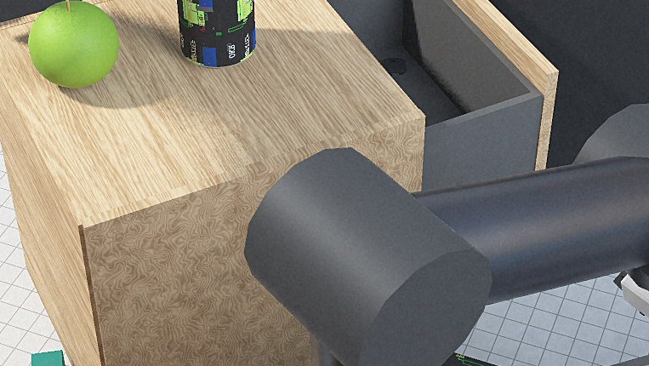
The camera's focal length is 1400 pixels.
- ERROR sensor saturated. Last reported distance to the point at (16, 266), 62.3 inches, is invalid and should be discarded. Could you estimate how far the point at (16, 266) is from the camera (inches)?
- Roughly 57.9 inches
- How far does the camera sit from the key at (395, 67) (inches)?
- Roughly 57.1 inches
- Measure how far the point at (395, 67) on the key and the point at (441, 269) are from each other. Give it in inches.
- Roughly 29.4 inches
